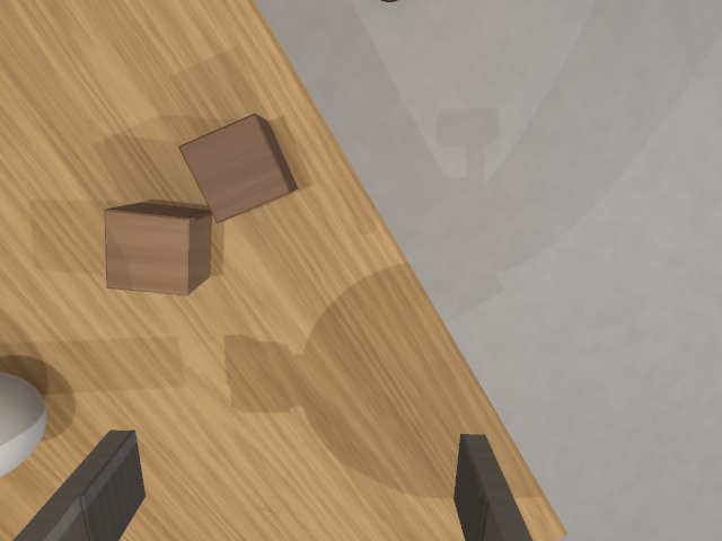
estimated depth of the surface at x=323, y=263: 16.4 cm.
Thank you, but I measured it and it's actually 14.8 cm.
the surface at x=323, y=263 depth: 14.8 cm.
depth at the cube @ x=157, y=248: 12 cm.
